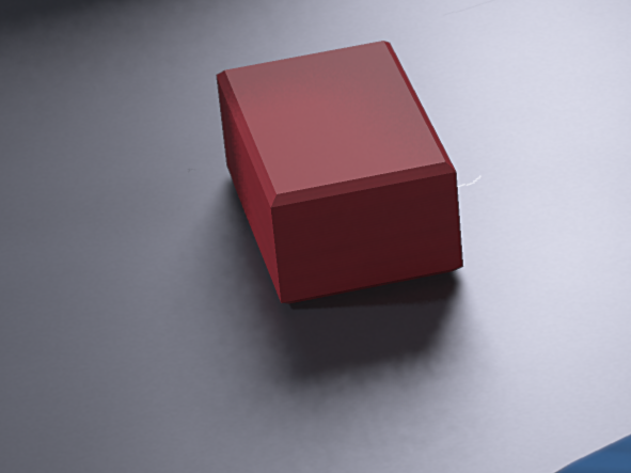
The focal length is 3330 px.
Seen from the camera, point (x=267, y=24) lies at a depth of 0.53 m.
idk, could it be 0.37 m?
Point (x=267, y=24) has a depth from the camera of 0.53 m.
